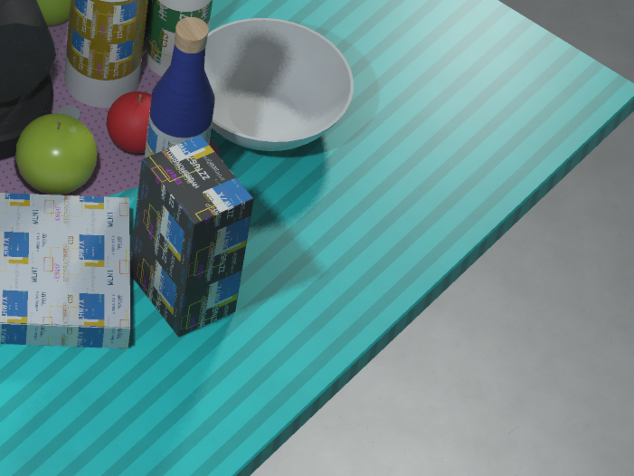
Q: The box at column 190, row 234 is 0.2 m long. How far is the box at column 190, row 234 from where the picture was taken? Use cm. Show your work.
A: Physical span = 20.0 cm (your figure)
Endpoints: (179, 336), (202, 137)
Span in pixels = √((202 - 179)² + (336 - 137)²) = 200 px
Focal length ≈ 2780 px
Distance = focal length × physical span / span in pixels = 2780 × 20.0 / 200 = 278.0 cm
